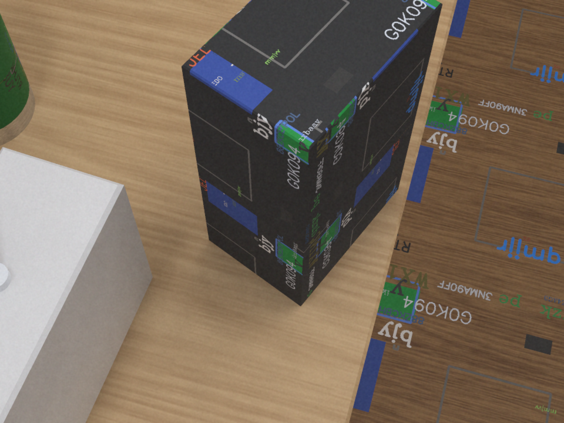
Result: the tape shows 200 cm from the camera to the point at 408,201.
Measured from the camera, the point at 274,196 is 51.3 cm away.
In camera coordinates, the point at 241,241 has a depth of 60.5 cm.
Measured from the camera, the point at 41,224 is 50.1 cm away.
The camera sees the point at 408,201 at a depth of 200 cm.
